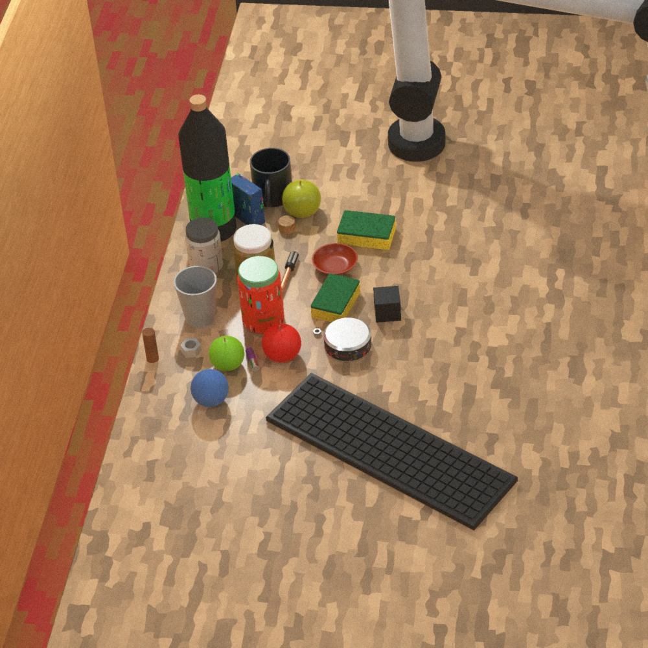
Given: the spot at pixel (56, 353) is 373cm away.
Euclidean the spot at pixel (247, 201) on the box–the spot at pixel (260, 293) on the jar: 27cm
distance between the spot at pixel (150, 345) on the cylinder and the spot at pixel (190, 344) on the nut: 7cm
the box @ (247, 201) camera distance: 320cm
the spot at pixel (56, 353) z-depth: 373cm
